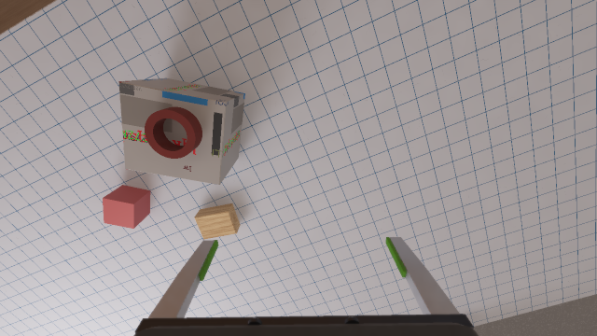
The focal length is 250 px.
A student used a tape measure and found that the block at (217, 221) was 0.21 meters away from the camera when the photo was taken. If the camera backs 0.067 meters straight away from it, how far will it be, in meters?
0.277 meters

